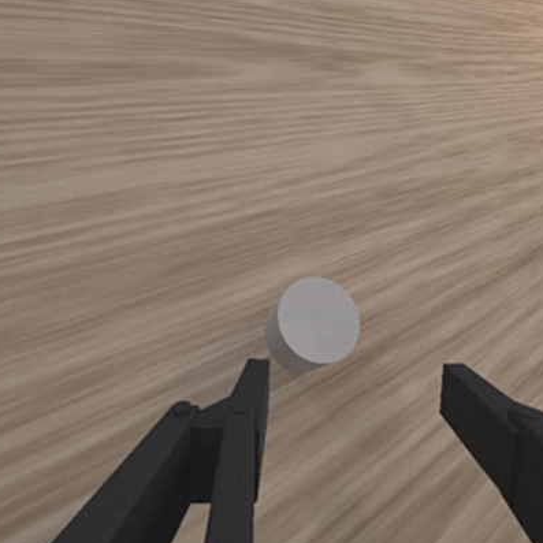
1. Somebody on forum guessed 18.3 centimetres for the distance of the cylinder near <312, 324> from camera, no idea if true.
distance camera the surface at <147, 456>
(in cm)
6.9
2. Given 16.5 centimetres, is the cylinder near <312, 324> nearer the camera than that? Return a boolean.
true
